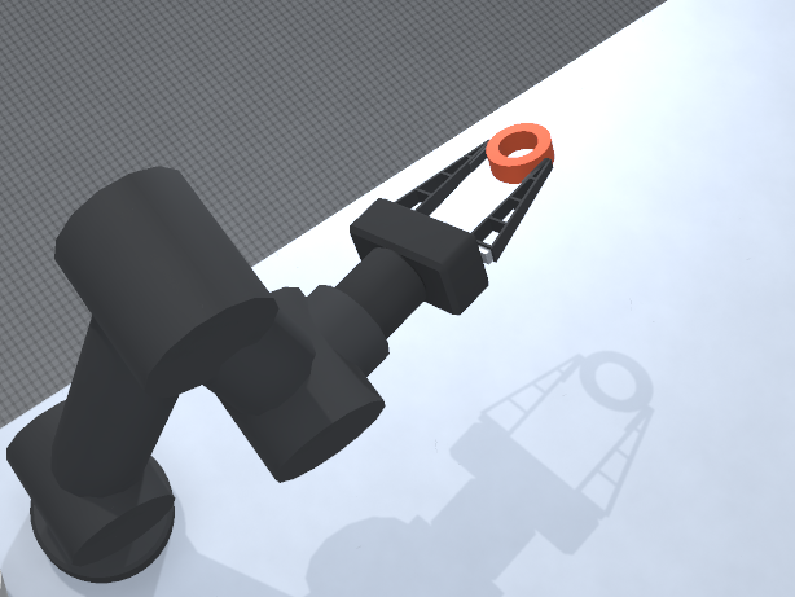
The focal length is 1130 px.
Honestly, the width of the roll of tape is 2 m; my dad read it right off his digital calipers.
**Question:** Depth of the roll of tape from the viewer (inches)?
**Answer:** The roll of tape sits about 36.5 inches away.

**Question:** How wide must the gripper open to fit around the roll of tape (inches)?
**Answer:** It looks closer to 2 inches, so I'd double-check that 2 m.

